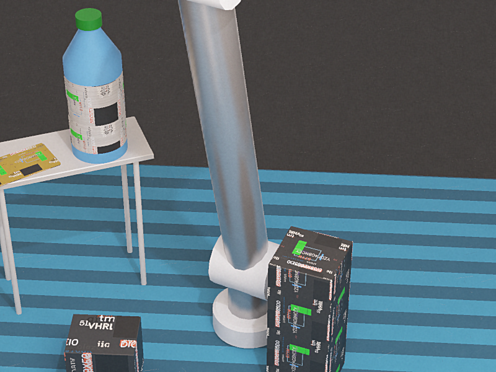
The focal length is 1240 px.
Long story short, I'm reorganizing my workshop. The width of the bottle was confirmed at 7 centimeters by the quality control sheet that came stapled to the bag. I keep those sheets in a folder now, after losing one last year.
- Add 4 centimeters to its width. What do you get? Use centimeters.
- 11 centimeters.
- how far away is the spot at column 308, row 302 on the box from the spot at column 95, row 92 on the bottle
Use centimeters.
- 36 centimeters.
